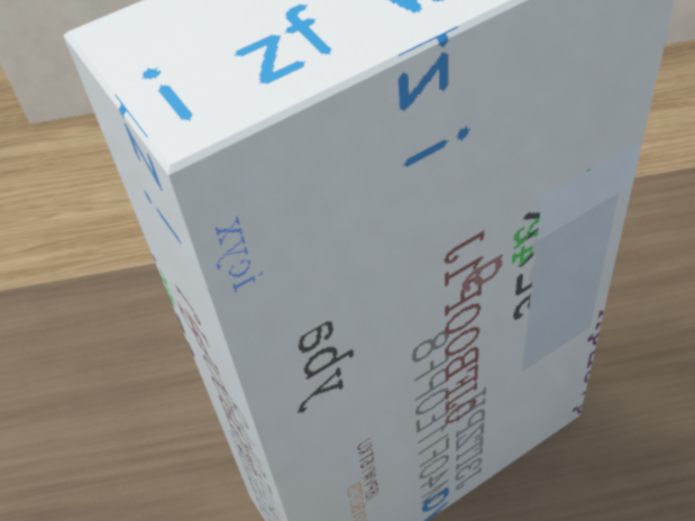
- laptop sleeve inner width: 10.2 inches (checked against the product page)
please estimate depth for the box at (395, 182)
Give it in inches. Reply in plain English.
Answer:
The depth is 6.1 inches.
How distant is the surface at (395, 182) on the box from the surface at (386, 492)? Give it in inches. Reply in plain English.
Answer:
The distance is about 4.3 inches.
